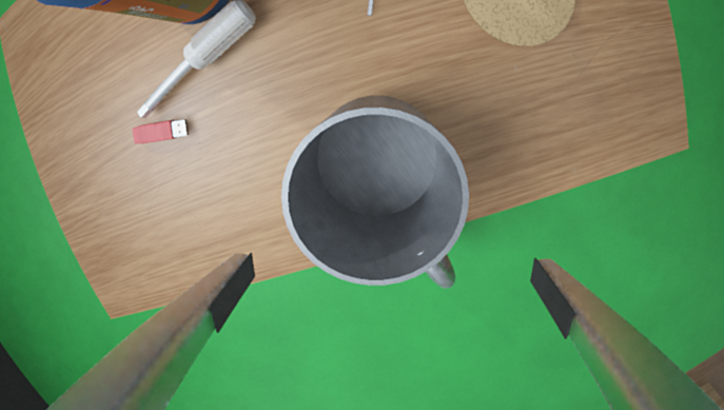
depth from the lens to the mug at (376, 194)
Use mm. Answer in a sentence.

The distance between the lens and the mug at (376, 194) is 281 millimetres.

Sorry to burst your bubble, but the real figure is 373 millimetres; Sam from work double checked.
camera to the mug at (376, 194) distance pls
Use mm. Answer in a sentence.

The distance from the camera to the mug at (376, 194) is 373 millimetres.

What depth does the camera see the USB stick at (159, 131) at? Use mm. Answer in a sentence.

The camera sees the USB stick at (159, 131) at a depth of 354 millimetres.

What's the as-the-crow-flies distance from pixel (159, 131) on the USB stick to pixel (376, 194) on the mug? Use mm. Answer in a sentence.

Going straight from pixel (159, 131) on the USB stick to pixel (376, 194) on the mug covers 232 millimetres.

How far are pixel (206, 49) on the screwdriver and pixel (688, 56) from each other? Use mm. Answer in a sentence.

A straight line from pixel (206, 49) on the screwdriver to pixel (688, 56) would be 512 millimetres long.

